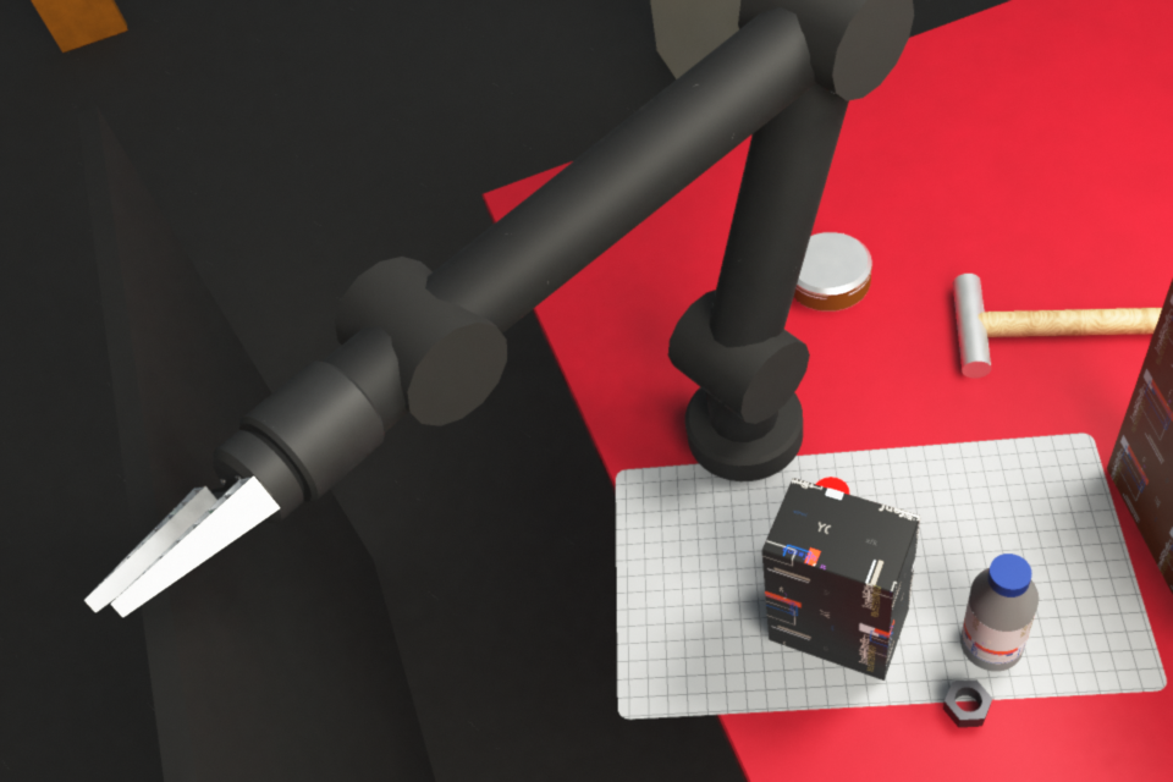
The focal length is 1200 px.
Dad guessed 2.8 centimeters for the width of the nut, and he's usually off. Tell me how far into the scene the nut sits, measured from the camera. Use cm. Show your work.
True size ~ 3.7 cm
Edge pixels: (943, 705), (991, 702)
Size in the image = sqrt((991 - 943)**2 + (705 - 702)**2) = 48 px
Distance = focal length * true size / size in the image = 1200 * 3.7 / 48 = 92.5 cm
